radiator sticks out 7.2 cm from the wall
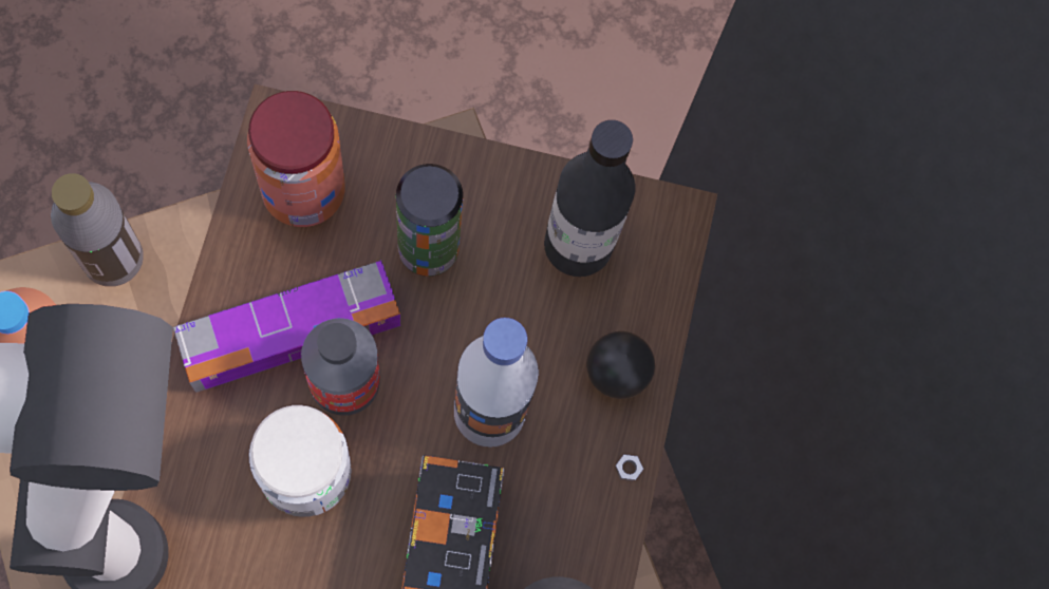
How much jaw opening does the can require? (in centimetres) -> 5 cm
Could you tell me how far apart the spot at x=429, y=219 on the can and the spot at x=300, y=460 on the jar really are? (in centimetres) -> 21.2 cm
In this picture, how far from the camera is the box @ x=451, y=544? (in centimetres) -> 111.4 cm
